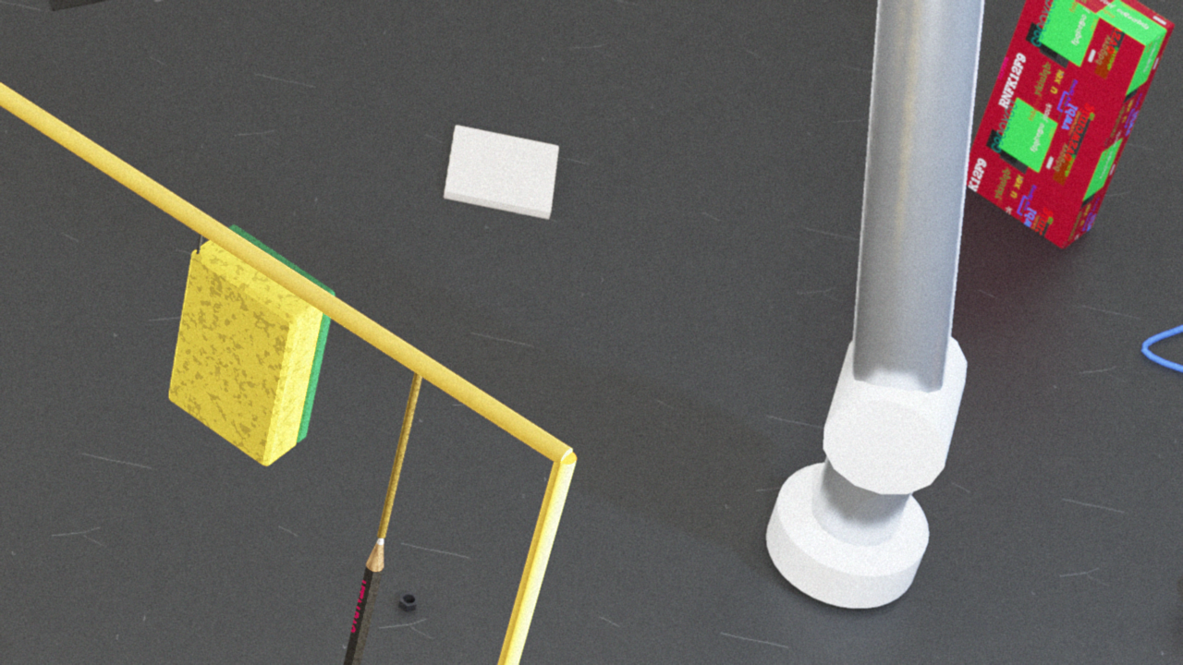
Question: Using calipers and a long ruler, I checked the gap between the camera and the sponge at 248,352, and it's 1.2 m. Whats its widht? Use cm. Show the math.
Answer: Distance ≈ 120.0 cm (your figure)
Opposite edges: (177, 340), (319, 369)
Apparent size = √((319 - 177)² + (369 - 340)²) = 145 px
Focal length ≈ 3120 px
True size = distance · apparent size / focal length = 120.0 · 145 / 3120 = 5.6 cm
